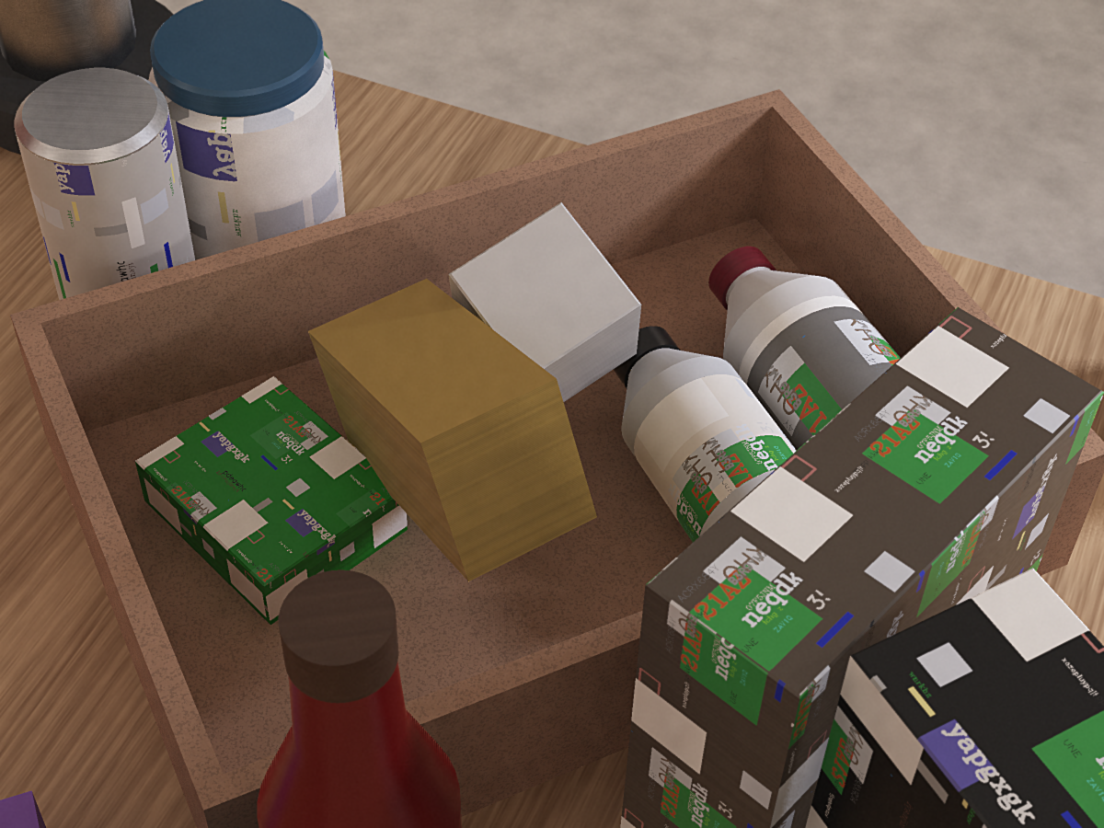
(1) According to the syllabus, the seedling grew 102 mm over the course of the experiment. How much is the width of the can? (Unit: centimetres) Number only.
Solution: 6.5
